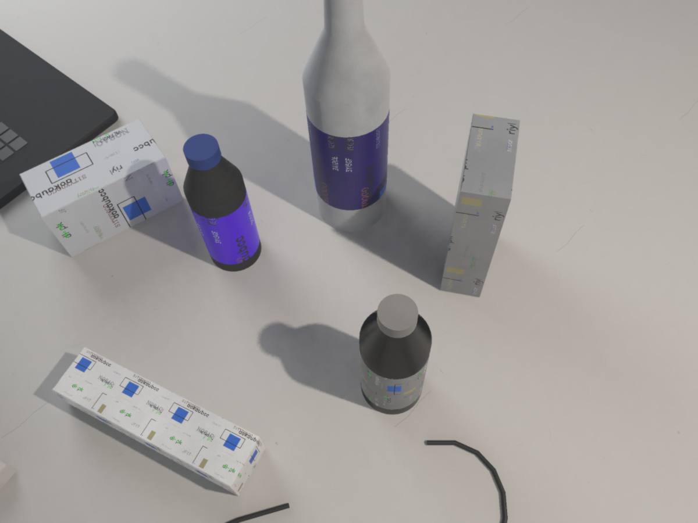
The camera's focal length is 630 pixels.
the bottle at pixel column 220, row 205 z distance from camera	56 cm
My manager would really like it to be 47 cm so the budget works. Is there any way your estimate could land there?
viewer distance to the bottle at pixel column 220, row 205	56 cm
